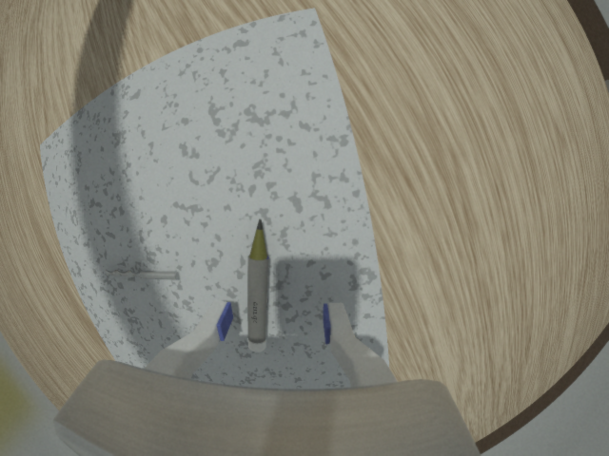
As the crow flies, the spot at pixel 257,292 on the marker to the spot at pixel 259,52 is 14.1 centimetres.
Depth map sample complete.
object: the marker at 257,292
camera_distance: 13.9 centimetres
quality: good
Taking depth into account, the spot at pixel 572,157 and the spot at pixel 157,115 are 34 centimetres apart.
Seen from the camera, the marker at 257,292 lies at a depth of 13.9 centimetres.
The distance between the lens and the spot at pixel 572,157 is 12.7 centimetres.
